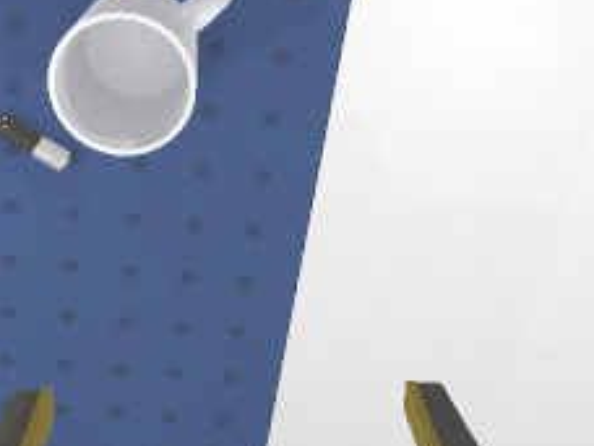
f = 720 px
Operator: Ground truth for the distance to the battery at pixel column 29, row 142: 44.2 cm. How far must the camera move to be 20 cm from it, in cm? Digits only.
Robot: 24.2
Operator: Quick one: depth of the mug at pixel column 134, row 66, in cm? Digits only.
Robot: 44
